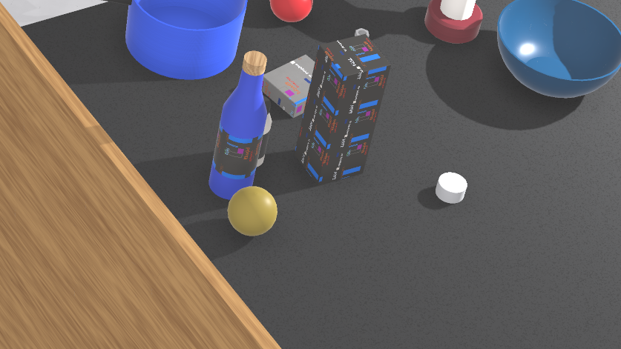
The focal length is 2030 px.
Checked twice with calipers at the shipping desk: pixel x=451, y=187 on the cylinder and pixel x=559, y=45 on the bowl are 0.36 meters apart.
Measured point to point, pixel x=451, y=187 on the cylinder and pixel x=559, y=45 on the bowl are 0.36 meters apart.
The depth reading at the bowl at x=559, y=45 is 2.78 meters.
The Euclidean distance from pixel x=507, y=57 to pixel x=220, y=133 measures 0.46 meters.
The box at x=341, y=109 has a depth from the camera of 2.43 meters.
